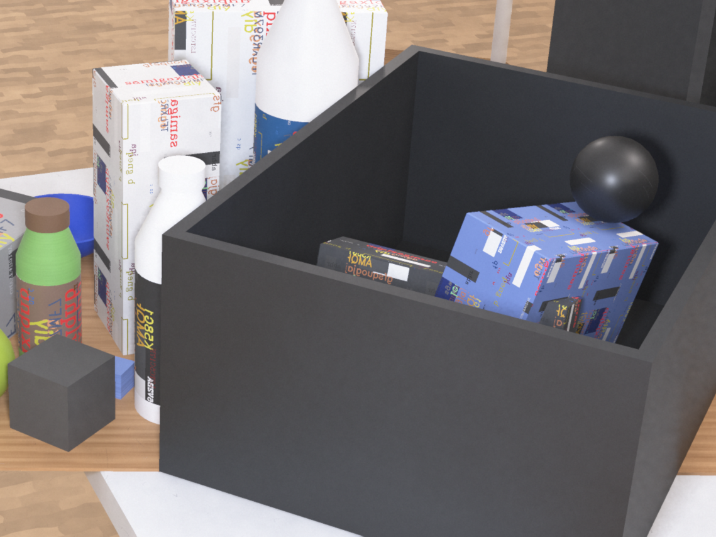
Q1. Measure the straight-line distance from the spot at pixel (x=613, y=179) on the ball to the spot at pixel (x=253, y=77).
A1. 30.4 centimetres

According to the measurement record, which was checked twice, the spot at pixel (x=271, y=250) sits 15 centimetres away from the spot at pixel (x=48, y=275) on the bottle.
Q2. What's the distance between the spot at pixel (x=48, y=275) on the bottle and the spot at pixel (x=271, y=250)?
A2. I get 15 centimetres.

